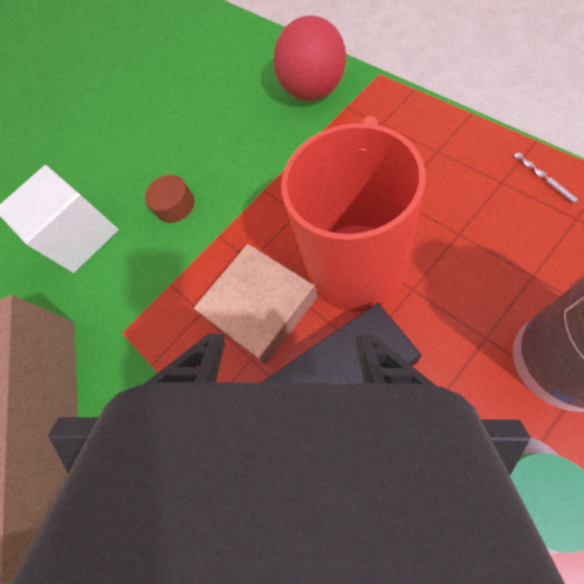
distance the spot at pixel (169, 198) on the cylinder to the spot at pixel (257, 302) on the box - 5.3 inches
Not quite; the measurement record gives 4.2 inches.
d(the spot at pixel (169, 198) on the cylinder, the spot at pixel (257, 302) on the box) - 4.2 inches
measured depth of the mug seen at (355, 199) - 8.5 inches
